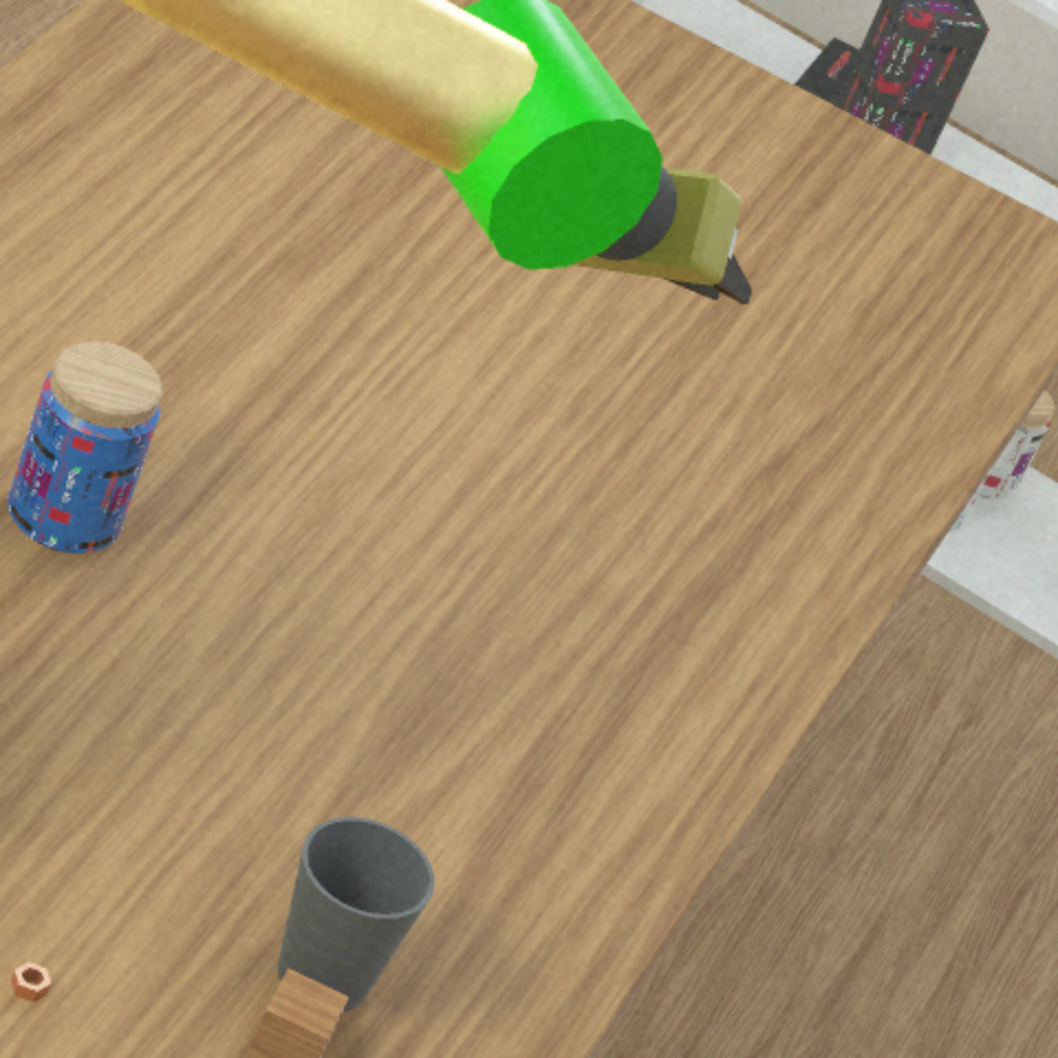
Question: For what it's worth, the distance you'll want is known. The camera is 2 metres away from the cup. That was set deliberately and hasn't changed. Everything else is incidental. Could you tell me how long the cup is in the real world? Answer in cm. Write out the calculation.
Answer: Depth ~ 200.0 cm (as stated)
Edges: (317, 981), (387, 824)
Size in the image = sqrt((387 - 317)**2 + (981 - 824)**2) = 172 px
Focal length ~ 4180 px
Physical size = depth * size in the image / focal length = 200.0 * 172 / 4180 = 8.2 cm
